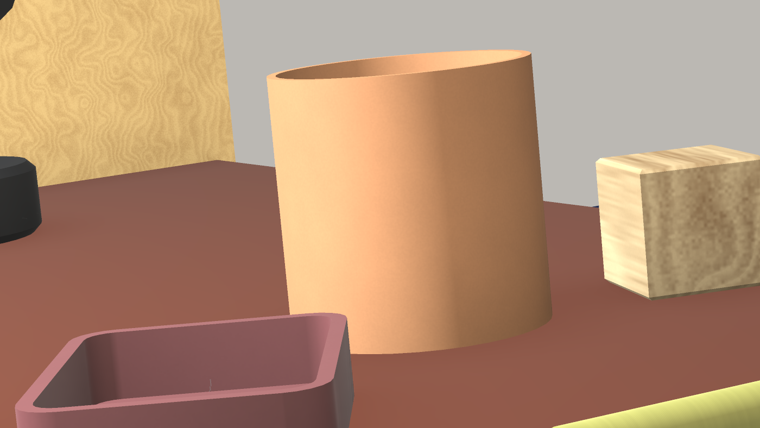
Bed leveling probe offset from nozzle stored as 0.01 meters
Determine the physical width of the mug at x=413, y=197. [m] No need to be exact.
about 0.09 meters

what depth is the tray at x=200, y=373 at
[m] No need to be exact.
about 0.64 meters

